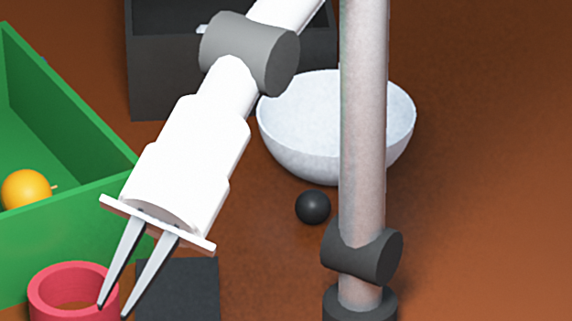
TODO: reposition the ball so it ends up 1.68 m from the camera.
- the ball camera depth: 2.21 m
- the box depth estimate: 2.09 m
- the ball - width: 0.04 m
